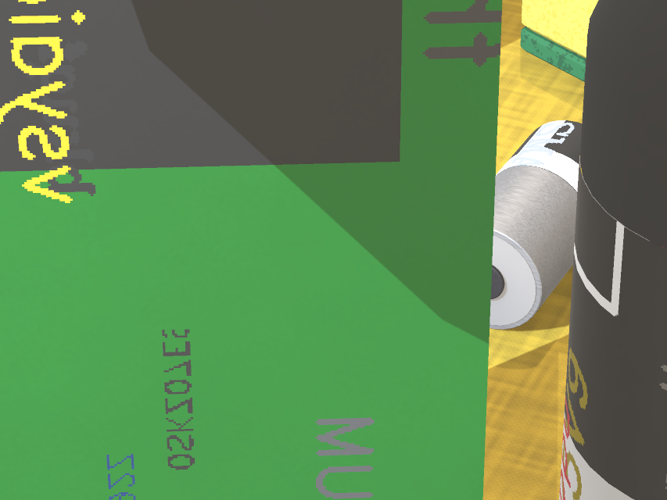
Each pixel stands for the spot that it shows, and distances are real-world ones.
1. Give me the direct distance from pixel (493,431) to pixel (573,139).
8.1 cm
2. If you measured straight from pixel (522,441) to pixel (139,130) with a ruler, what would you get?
23.8 cm
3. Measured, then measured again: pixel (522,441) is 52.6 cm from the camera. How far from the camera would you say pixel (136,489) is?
34.5 cm
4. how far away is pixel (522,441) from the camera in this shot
52.6 cm
